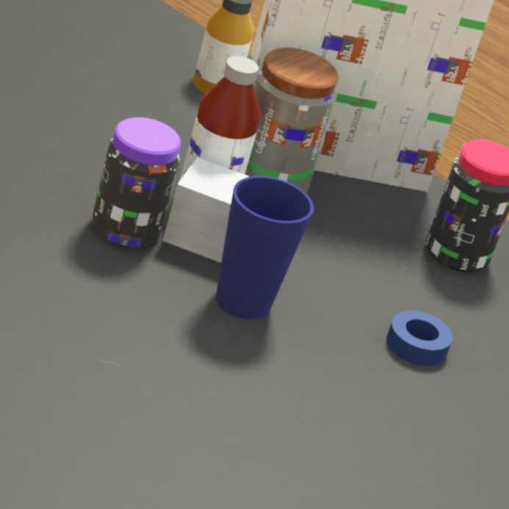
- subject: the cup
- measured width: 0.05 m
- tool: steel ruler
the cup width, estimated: 0.05 m.
